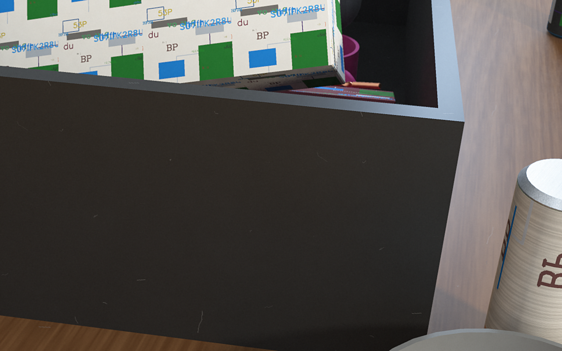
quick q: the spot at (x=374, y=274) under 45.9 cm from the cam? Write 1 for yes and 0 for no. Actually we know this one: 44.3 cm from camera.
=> 1
